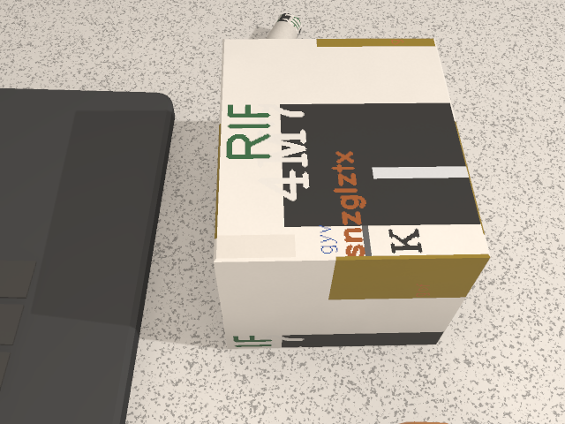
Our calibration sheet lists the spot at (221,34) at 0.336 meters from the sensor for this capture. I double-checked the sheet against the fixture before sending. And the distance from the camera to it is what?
Depth: 0.336 meters.
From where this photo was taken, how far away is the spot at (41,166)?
It's 0.266 meters away.
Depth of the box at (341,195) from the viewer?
0.187 meters.
